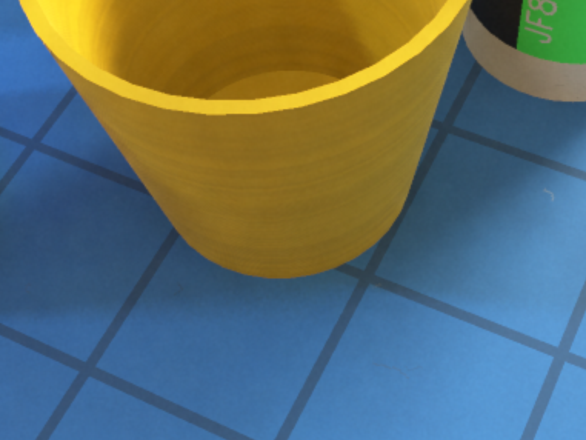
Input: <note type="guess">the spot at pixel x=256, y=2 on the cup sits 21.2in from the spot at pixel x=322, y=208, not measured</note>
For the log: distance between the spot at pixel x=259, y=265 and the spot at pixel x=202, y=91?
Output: 2.2in
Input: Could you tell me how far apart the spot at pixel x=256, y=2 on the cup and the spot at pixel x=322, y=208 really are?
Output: 2.8in
